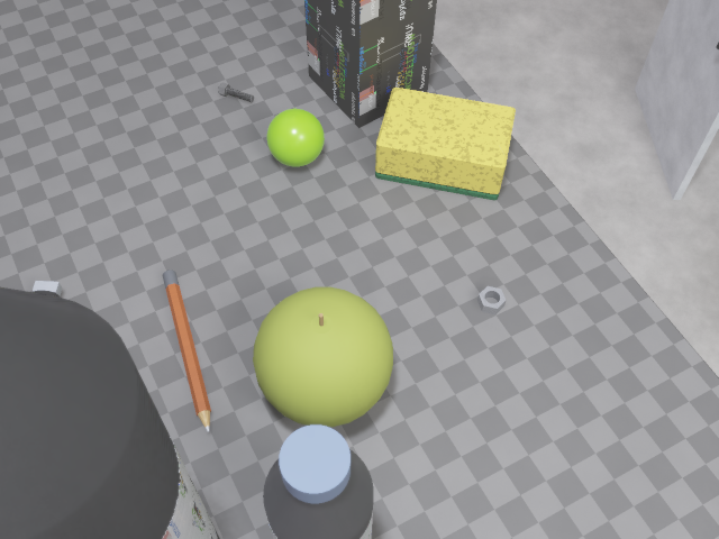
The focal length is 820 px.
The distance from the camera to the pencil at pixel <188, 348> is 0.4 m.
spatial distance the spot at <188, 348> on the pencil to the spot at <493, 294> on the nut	0.16 m
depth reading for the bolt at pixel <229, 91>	0.5 m
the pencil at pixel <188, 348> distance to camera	0.4 m
